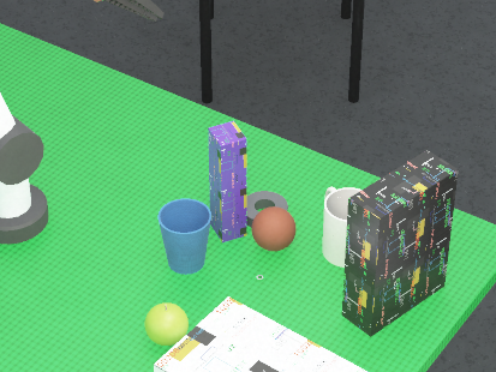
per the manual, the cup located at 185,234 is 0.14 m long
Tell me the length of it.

0.14 m

